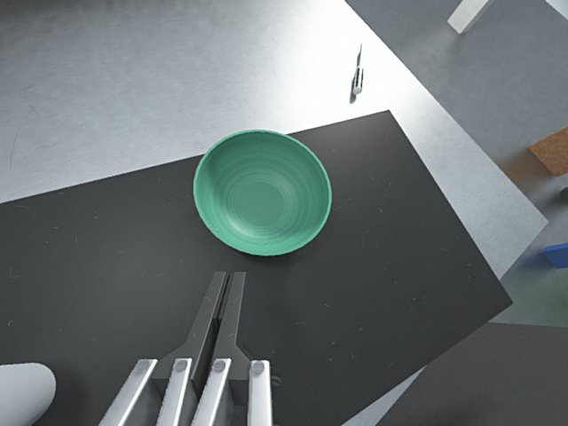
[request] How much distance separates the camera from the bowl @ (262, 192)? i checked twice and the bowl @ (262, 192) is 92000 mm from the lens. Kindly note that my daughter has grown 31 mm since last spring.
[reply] About 334 mm, going by the photo. Is 92000 mm a typo?
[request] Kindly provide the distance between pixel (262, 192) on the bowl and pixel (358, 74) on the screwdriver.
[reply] Approx. 293 mm
